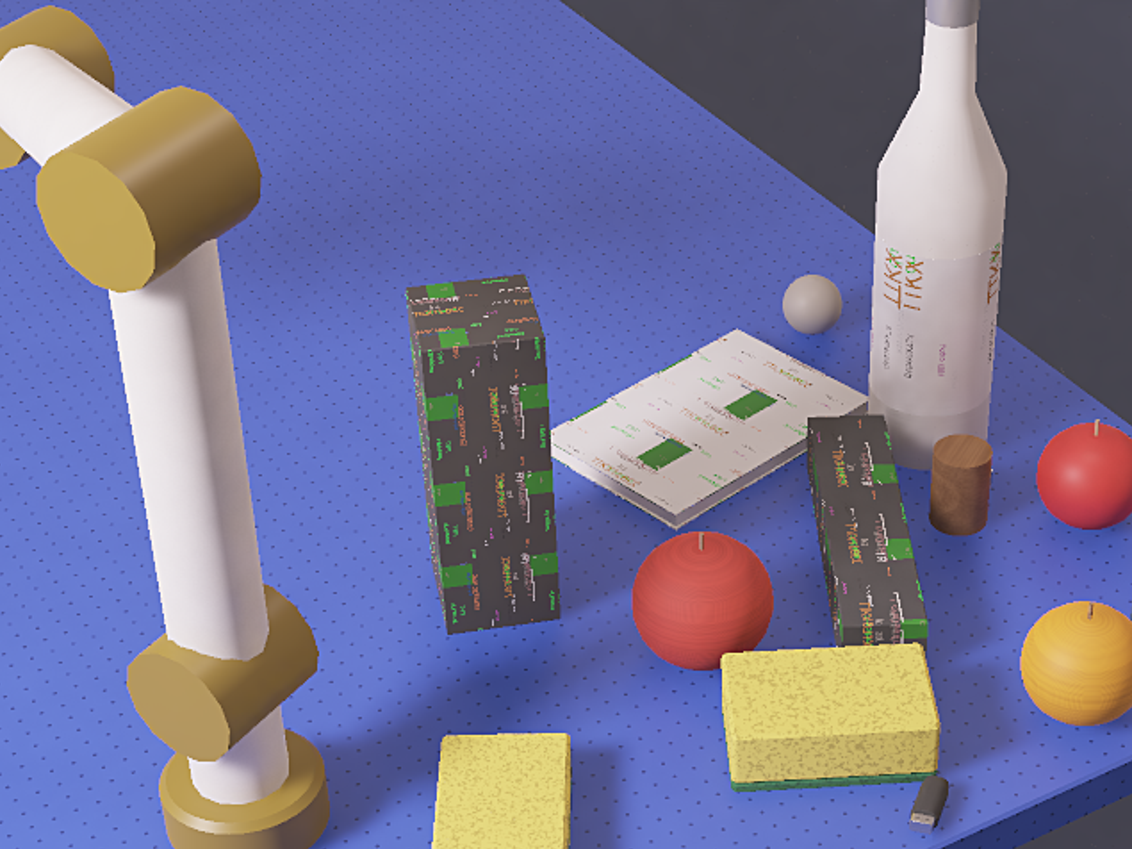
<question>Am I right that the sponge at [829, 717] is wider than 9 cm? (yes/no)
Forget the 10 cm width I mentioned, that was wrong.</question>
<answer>no</answer>
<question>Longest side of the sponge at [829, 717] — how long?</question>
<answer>roughly 11 cm</answer>
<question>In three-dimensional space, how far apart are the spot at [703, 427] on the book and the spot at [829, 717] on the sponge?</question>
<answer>roughly 32 cm</answer>
